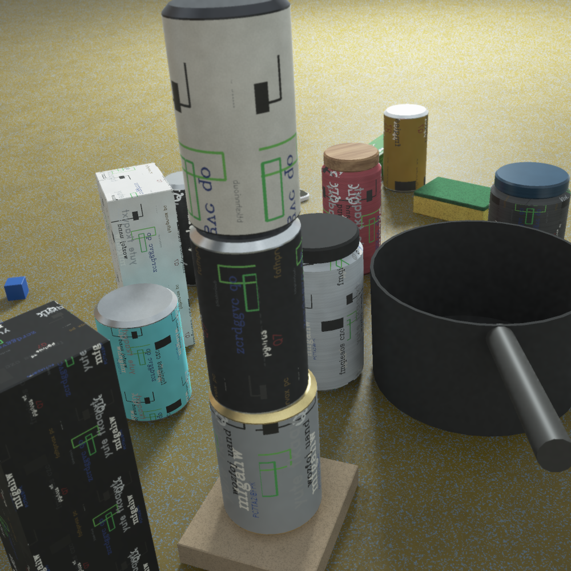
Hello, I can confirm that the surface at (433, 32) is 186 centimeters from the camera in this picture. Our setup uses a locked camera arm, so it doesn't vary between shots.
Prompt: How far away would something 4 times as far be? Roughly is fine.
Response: 744 centimeters

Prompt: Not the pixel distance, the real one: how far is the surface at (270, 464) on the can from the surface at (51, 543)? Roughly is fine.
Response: Approximately 12 centimeters

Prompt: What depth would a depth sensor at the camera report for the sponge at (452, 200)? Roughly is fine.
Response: Approximately 82 centimeters

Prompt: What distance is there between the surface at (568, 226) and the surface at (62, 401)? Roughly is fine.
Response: Approximately 65 centimeters

